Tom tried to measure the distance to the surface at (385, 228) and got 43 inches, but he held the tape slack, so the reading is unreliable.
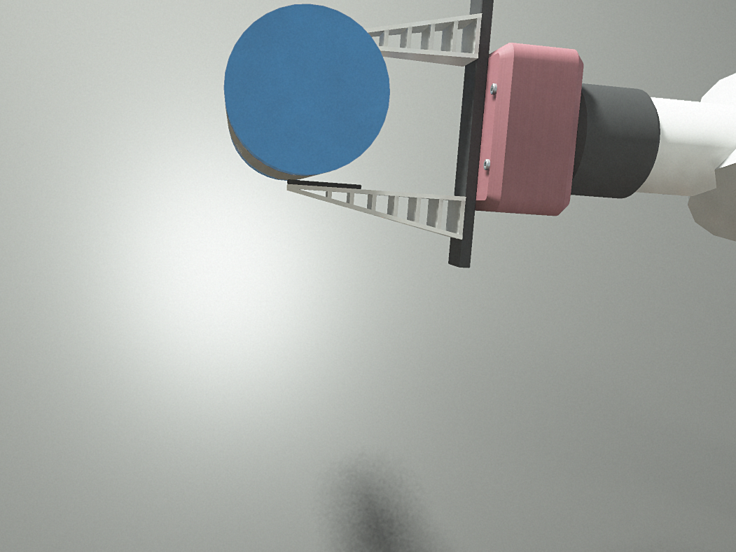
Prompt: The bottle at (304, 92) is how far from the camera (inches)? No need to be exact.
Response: 10 inches.

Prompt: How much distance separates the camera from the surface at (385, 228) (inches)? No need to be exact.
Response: 24 inches.

